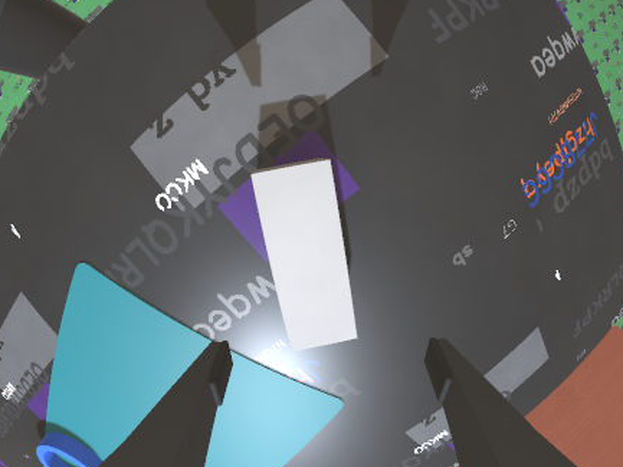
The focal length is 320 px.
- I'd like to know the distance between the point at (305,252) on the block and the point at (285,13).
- roughly 6.2 in
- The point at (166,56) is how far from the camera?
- roughly 7 in
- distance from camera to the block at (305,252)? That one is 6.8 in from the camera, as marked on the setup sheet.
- 6.8 in
